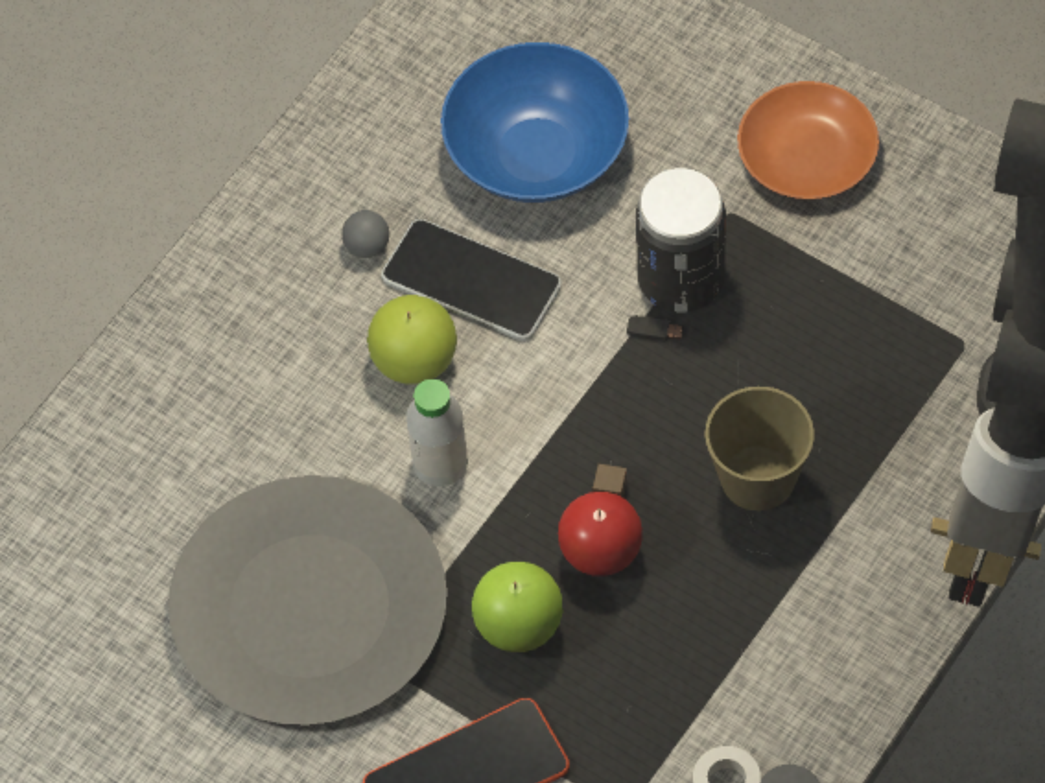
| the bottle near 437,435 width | 0.05 m |
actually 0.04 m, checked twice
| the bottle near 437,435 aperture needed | 0.04 m |
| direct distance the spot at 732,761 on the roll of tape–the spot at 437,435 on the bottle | 0.33 m |
